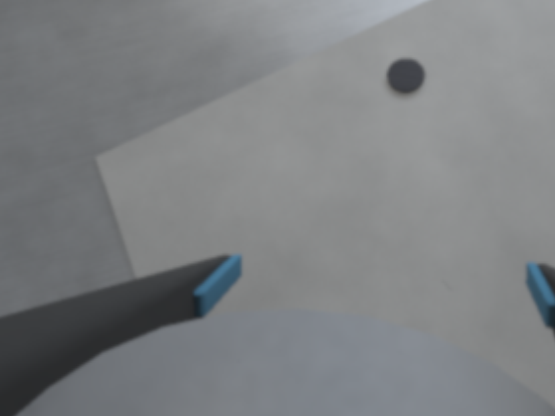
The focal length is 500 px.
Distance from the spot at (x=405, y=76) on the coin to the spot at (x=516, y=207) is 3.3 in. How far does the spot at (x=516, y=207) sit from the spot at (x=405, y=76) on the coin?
3.3 in
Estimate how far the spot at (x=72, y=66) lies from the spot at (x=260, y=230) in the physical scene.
roughly 5.4 in
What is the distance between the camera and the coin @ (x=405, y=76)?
roughly 9.3 in
